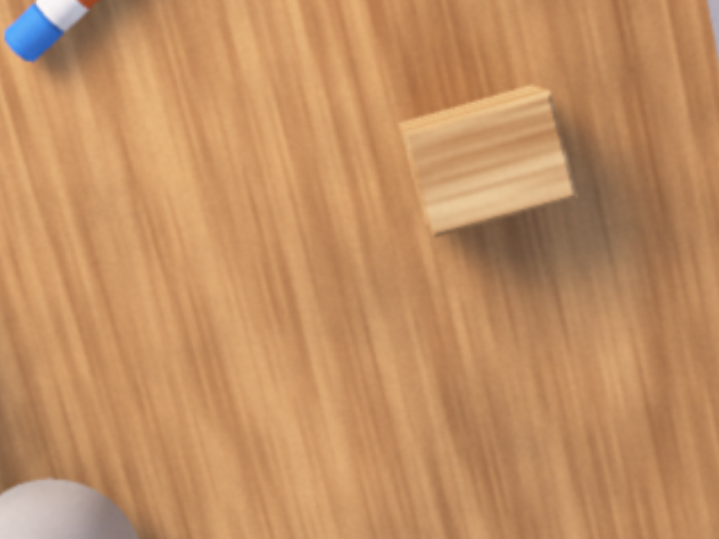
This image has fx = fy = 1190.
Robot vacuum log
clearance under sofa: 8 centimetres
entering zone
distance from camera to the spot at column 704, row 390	32 centimetres.
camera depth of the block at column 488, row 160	27 centimetres.
